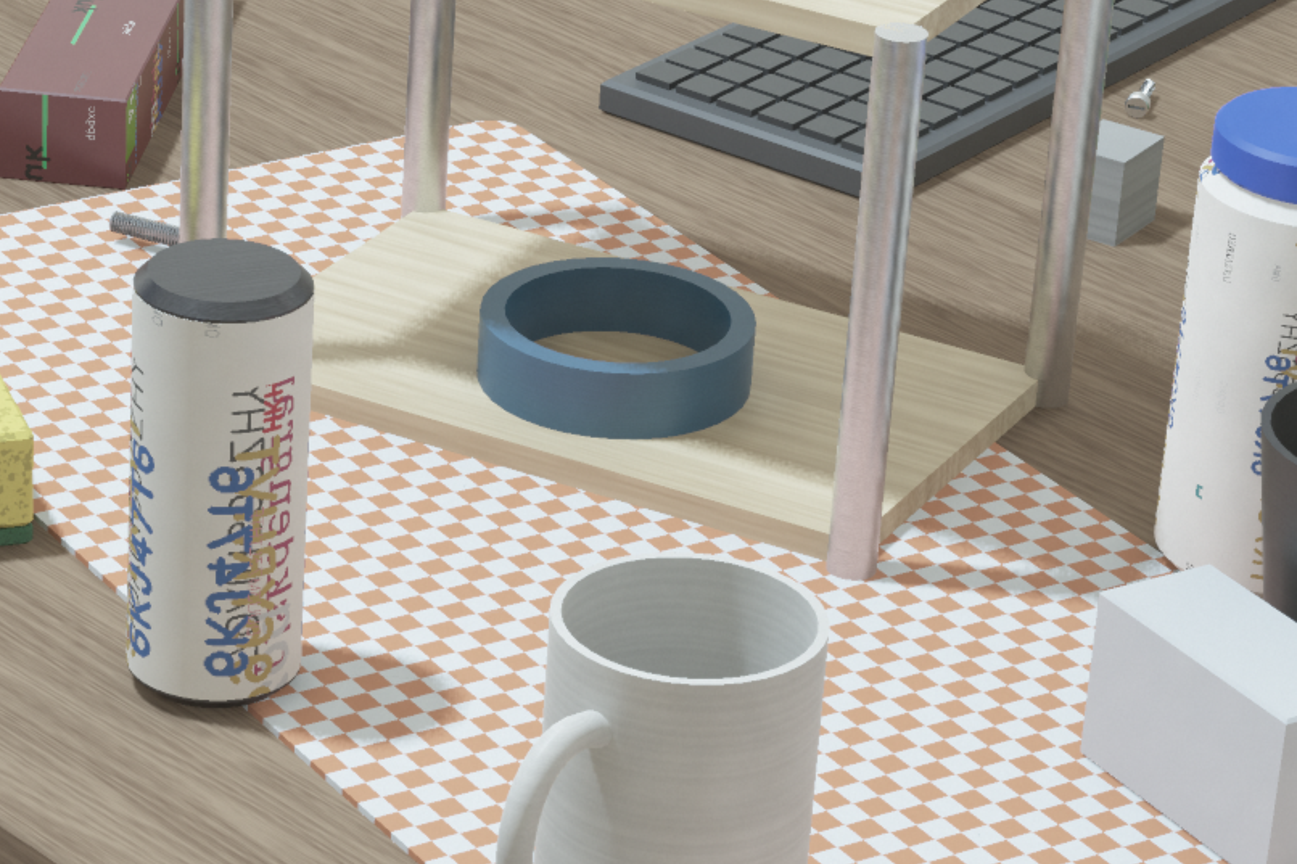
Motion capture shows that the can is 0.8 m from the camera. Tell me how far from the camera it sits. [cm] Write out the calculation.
Depth ≈ 80.0 cm (from the question)
There's nothing to calculate: the depth is 80.0 cm.
